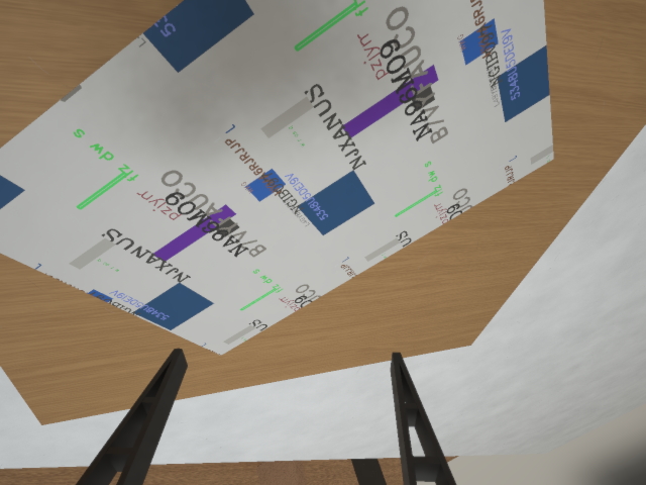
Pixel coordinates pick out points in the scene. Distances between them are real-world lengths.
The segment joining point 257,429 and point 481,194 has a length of 14.5 inches.
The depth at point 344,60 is 7.3 inches.
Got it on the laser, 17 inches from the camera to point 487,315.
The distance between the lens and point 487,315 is 17 inches.
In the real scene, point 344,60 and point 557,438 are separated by 53.5 inches, point to point.
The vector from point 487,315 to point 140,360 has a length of 13.6 inches.
